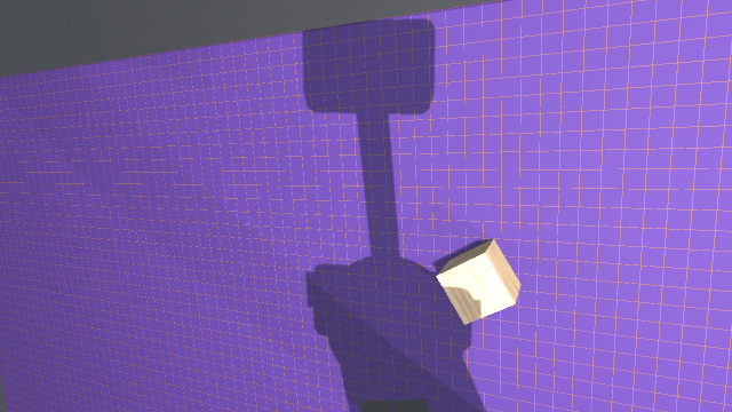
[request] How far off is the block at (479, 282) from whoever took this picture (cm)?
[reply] 31.7cm
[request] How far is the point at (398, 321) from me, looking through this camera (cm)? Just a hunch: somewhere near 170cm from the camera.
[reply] 39.5cm
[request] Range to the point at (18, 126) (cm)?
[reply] 56.5cm
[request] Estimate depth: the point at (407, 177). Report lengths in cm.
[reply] 36.8cm
